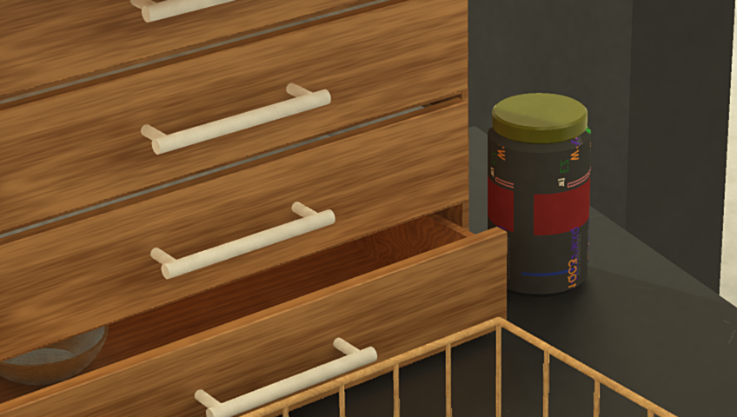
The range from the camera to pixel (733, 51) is 4.47 m.
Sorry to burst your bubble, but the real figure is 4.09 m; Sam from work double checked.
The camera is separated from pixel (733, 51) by 4.09 m.
